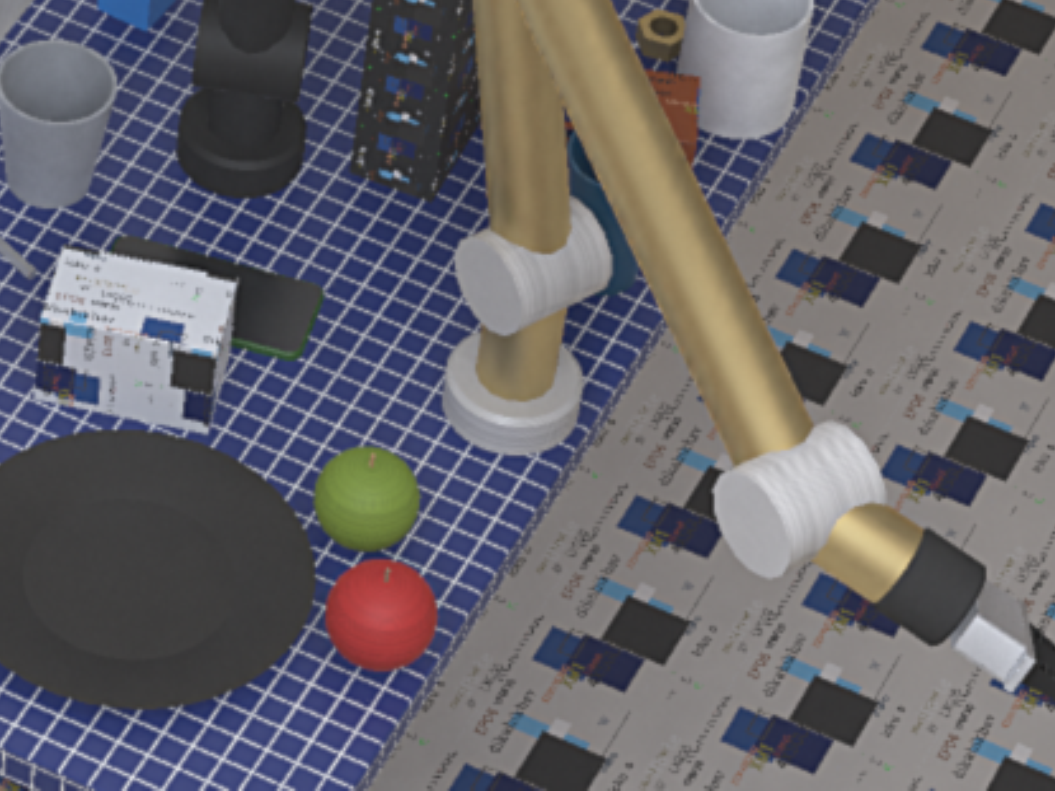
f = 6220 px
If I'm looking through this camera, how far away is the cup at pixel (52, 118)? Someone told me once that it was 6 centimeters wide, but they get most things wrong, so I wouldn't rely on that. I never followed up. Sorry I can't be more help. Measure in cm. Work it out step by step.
Physical size ≈ 7.0 cm
Opposite edges: (1, 124), (105, 124)
Size in the image = 105 - 1 = 104 px
Distance from the camera = focal length · physical size / size in the image = 6220 · 7.0 / 104 = 418.7 cm
